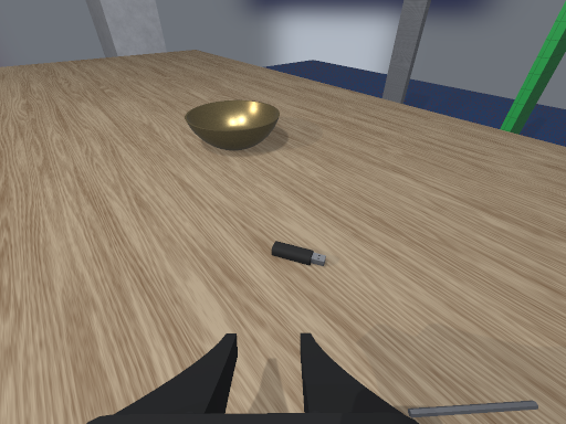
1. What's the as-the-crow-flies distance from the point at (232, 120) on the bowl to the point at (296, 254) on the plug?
33.6 cm
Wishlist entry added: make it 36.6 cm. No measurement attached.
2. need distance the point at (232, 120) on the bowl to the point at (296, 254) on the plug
33.6 cm
